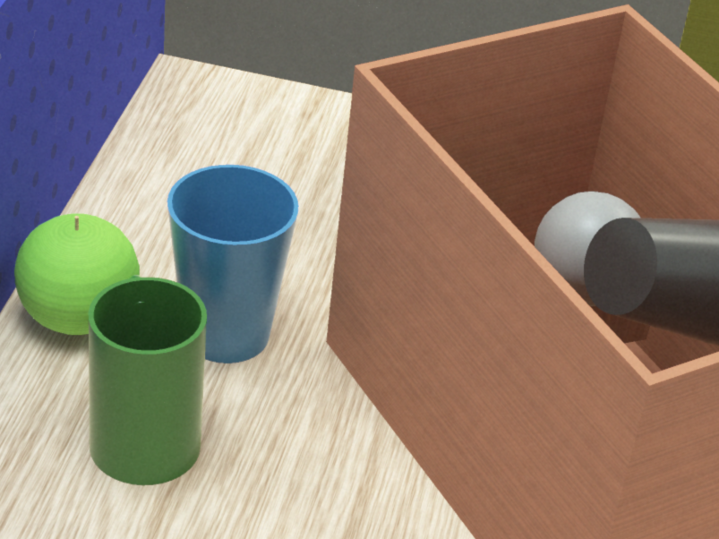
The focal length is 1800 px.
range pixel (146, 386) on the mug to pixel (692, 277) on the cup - 31.7 centimeters
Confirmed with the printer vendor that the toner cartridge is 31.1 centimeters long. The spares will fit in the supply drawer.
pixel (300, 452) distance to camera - 112.6 centimeters
